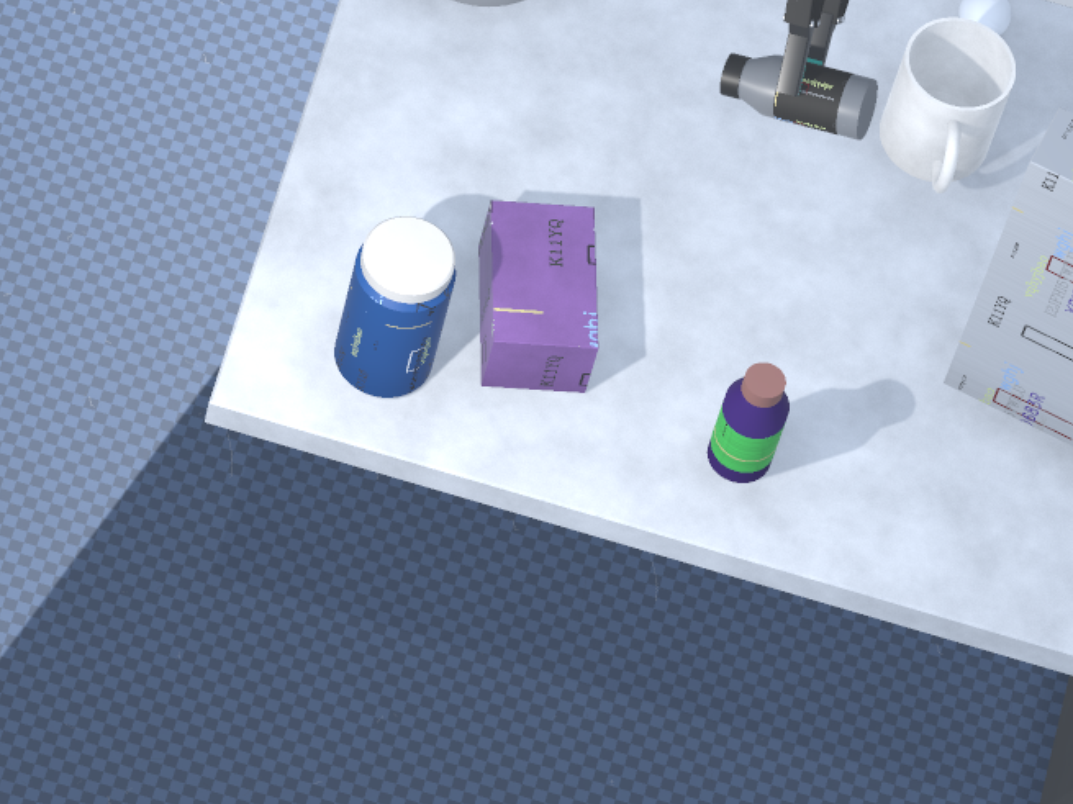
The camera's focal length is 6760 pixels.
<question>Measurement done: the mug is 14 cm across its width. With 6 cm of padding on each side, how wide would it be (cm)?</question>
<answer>That would be 26 cm.</answer>
